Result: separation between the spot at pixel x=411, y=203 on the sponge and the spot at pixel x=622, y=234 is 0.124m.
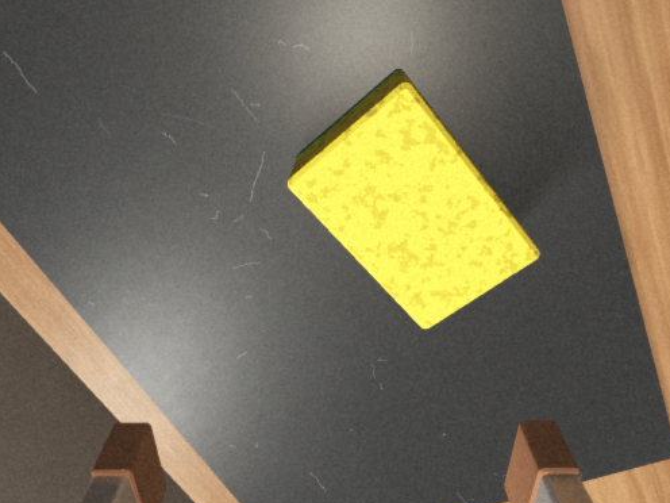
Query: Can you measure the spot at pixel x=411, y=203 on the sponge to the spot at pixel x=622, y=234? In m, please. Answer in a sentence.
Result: The Euclidean distance from the spot at pixel x=411, y=203 on the sponge to the spot at pixel x=622, y=234 measures 0.124m.
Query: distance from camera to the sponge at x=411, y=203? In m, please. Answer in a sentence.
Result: The camera is separated from the sponge at x=411, y=203 by 0.214m.
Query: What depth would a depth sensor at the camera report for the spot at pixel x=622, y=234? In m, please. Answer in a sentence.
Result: The distance between the lens and the spot at pixel x=622, y=234 is 0.261m.
